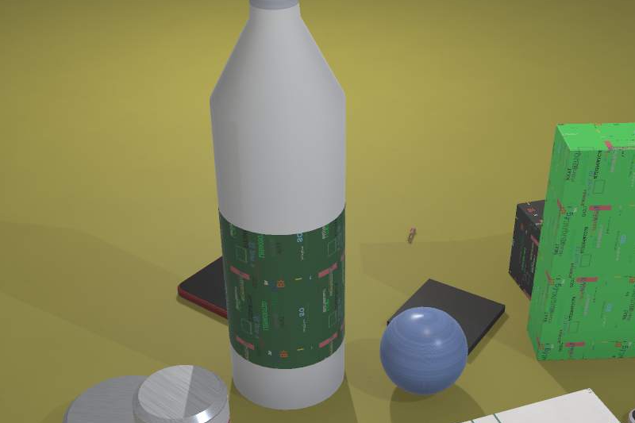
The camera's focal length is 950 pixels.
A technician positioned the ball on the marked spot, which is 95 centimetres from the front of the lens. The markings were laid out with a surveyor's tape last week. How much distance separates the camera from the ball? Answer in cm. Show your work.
Depth = 95.0 cm (from the question)
No estimate is needed, so the answer is 95.0 cm.
